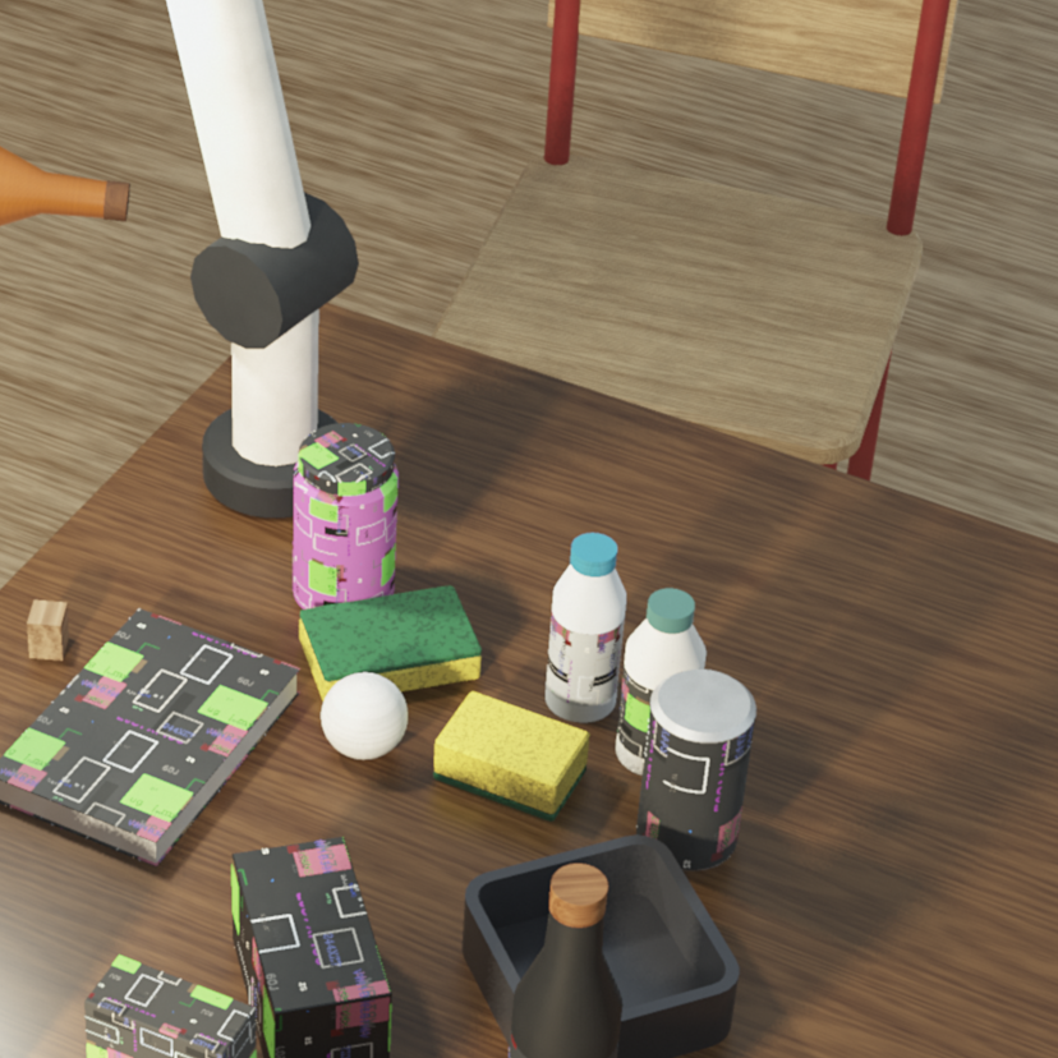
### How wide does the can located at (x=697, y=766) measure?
Looks like 0.06 metres.

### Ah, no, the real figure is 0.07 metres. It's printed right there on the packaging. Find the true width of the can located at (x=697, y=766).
0.07 metres wide.

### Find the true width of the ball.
0.06 metres

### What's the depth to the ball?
The camera is 2.06 metres from the ball.

